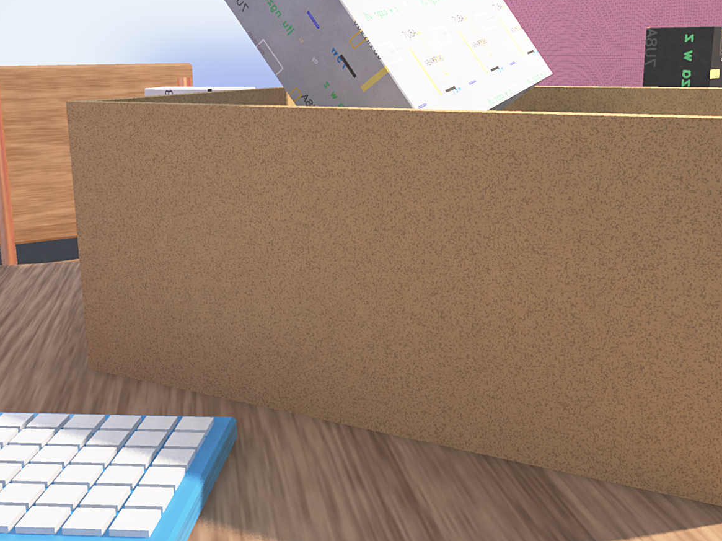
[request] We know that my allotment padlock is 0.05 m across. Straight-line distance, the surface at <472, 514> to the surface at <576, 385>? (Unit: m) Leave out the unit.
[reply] 0.08
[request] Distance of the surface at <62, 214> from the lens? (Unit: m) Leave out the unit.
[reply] 1.78
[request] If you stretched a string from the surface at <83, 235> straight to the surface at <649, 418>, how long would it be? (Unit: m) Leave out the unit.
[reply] 0.35
